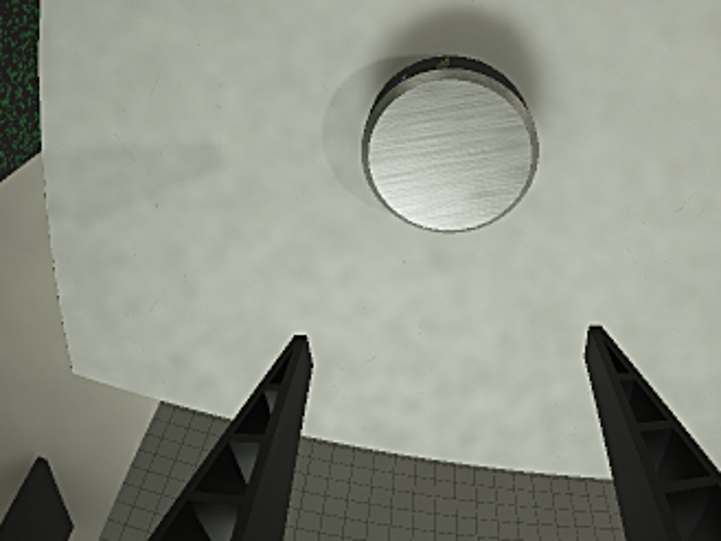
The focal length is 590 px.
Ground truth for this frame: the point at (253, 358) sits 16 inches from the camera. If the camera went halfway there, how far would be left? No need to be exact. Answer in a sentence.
Going by the figure you gave, it's 8 inches.
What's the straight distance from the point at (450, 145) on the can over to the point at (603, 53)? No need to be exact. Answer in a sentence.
It comes to 4 inches.
